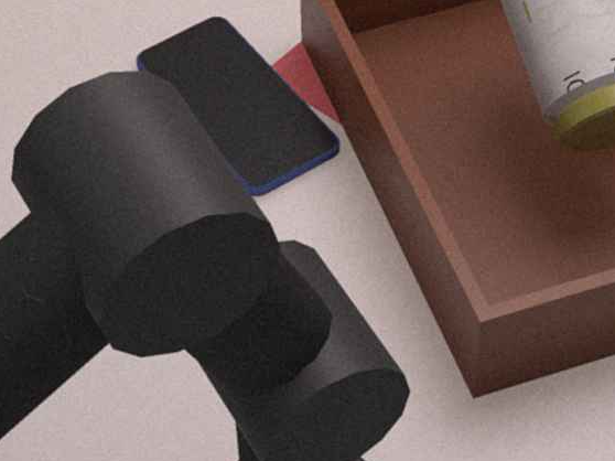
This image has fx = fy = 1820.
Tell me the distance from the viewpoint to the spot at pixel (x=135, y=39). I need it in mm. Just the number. 1218
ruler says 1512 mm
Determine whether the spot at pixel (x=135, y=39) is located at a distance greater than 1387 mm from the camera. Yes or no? yes
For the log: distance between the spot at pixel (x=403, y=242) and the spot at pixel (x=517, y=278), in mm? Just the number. 88
